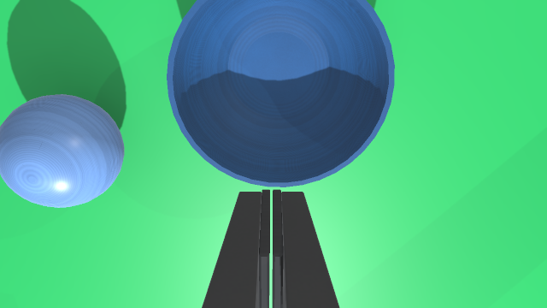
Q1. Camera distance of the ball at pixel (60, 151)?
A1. 0.19 m

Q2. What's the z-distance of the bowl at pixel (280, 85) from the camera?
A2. 0.24 m

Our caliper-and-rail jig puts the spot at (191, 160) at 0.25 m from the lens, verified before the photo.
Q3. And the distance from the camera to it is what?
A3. 0.25 m

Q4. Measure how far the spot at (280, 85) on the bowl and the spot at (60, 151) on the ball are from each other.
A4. 0.12 m

